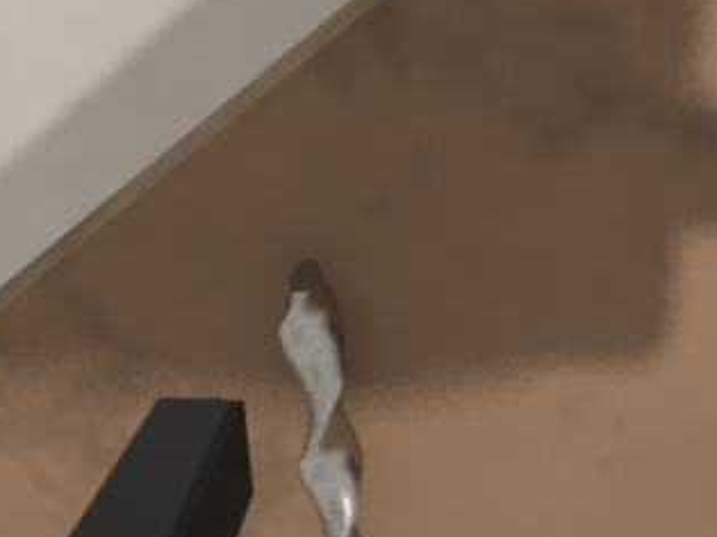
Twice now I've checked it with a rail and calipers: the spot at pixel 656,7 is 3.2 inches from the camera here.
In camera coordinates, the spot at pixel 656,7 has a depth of 3.2 inches.
